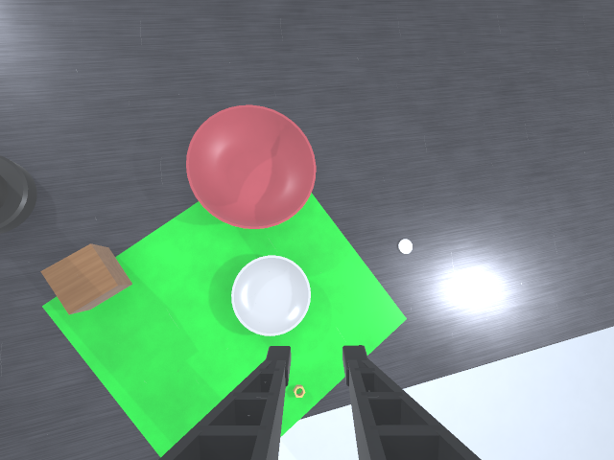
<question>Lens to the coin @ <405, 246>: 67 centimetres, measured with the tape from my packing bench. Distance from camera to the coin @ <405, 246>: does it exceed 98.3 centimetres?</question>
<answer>no</answer>
